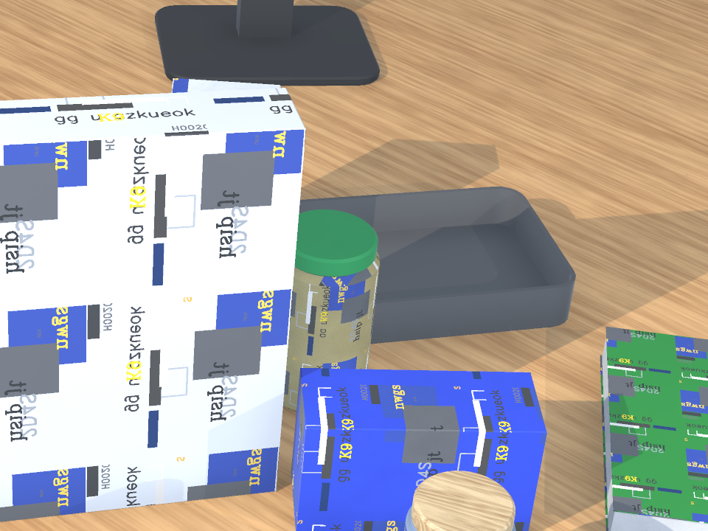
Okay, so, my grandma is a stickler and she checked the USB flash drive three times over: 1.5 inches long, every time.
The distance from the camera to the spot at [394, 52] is 73 inches.
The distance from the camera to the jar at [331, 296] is 49 inches.
